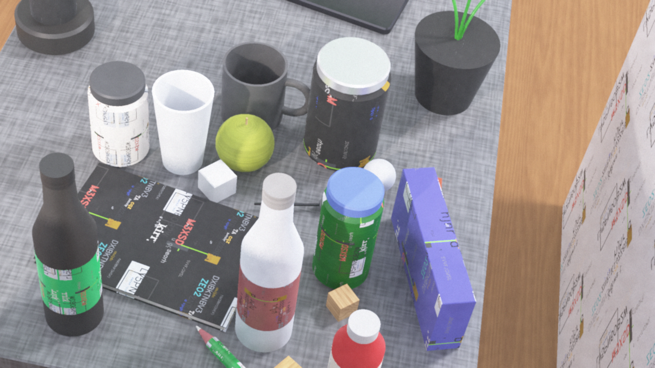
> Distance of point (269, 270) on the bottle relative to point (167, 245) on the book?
0.21 m
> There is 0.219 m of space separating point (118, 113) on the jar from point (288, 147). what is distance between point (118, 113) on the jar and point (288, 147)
0.219 m
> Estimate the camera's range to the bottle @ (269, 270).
1 m
